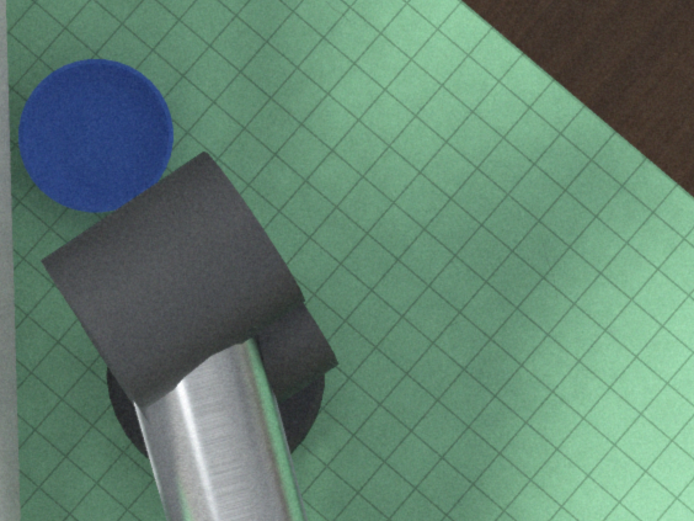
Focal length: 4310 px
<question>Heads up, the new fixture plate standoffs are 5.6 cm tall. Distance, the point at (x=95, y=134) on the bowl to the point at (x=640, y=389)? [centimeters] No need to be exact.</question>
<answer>around 38 cm</answer>
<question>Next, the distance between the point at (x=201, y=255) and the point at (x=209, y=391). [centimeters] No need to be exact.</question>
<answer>around 9 cm</answer>
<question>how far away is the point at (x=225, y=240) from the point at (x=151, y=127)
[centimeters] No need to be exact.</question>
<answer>around 33 cm</answer>
